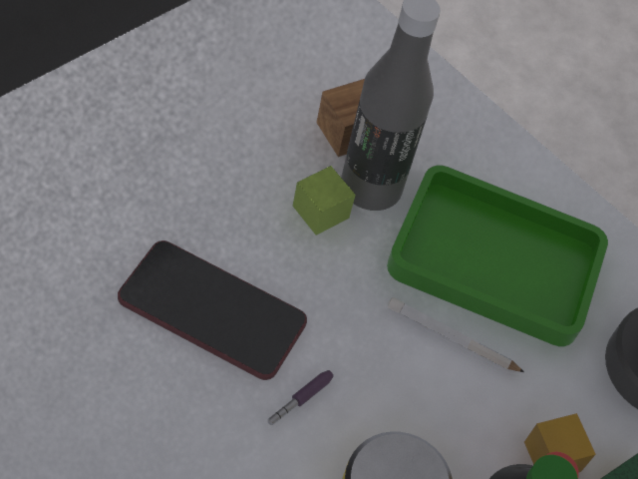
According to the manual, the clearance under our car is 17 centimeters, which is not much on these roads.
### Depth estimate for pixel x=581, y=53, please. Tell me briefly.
Its depth is about 245.5 centimeters.

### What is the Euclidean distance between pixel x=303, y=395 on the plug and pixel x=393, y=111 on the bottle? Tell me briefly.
I get 24.5 centimeters.

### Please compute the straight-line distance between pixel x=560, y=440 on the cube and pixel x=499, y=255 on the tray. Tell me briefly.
The distance is about 20.1 centimeters.

